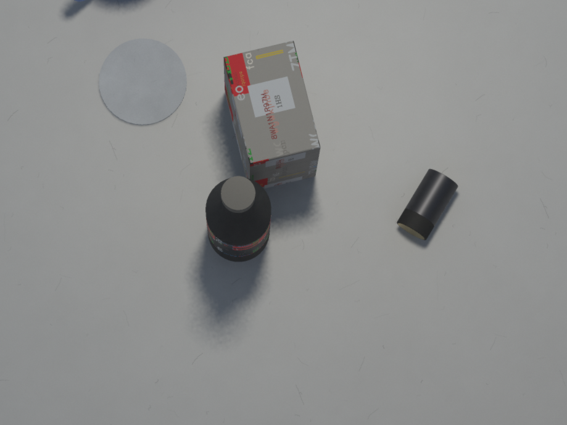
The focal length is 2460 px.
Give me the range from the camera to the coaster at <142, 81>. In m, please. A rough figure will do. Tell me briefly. Somewhere near 2.4 m.
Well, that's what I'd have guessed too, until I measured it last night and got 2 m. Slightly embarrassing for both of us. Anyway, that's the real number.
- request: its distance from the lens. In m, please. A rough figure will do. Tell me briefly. 2 m from the camera.
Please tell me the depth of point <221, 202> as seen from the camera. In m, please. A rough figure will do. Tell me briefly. 1.8 m.
